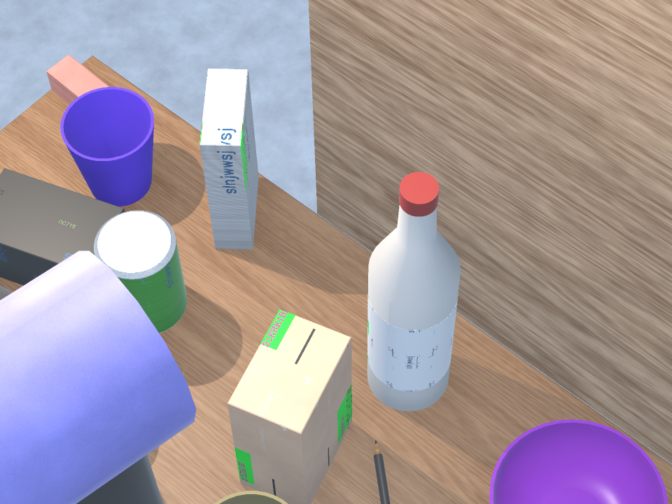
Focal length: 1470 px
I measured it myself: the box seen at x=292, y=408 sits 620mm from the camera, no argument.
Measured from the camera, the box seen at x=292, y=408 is 620mm away.
